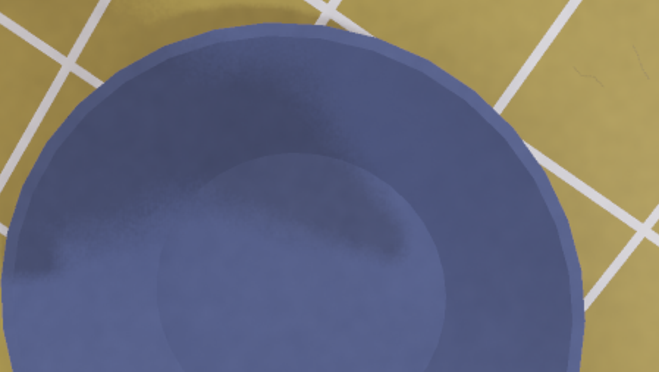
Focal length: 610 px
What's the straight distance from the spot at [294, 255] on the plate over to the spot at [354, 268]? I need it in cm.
1.7
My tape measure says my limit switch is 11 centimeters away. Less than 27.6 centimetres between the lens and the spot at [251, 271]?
yes
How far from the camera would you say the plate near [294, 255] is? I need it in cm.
17
